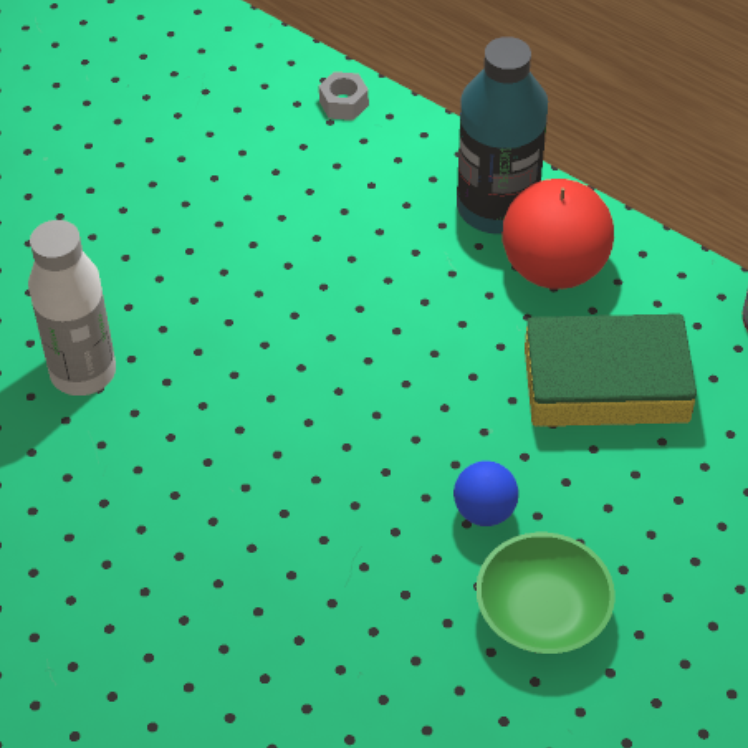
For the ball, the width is 39 millimetres.
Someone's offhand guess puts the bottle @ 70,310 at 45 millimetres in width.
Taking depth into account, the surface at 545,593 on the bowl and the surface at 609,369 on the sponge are 156 millimetres apart.
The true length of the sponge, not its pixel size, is 105 millimetres.
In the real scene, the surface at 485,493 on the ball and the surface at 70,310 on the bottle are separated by 278 millimetres, point to point.
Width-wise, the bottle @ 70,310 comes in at 43 millimetres.
